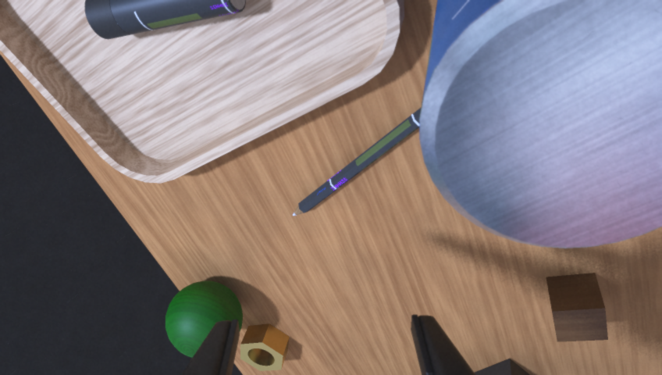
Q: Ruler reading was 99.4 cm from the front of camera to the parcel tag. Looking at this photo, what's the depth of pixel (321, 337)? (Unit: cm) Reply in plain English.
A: About 36.3 cm.
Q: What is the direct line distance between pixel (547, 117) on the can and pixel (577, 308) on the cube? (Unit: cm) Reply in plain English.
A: The distance is about 18.5 cm.
